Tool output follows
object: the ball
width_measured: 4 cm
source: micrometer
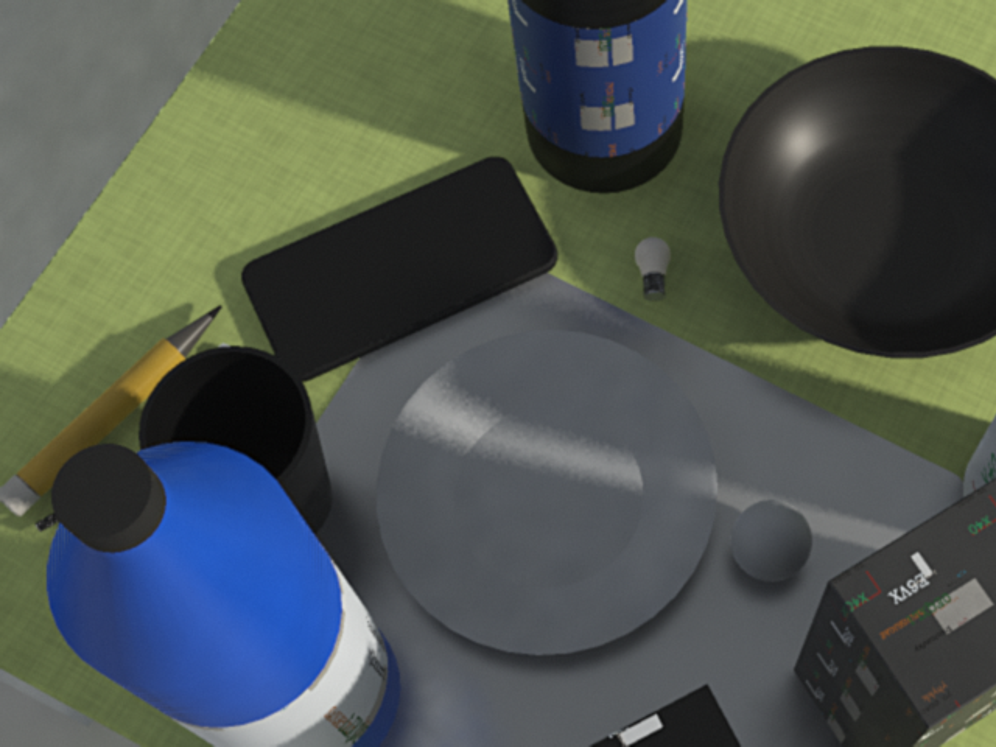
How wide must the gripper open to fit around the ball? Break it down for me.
Real size = 4.0 cm (from the question)
So the width is 4.0 cm.
